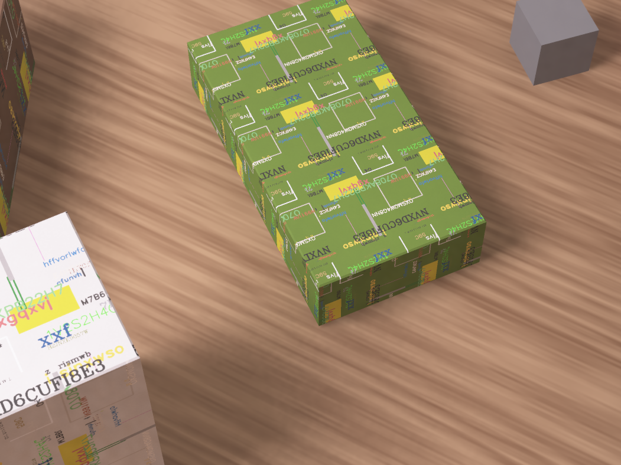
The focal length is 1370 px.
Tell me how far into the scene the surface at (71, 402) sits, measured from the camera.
Looks like 20.4 in.
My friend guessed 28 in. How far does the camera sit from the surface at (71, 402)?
About 20.4 in from the camera.
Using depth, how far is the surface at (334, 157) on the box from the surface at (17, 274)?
The distance is about 8 in.
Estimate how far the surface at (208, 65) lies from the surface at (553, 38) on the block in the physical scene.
Close to 7.3 in.
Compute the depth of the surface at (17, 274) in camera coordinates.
I'd estimate 21.2 in.
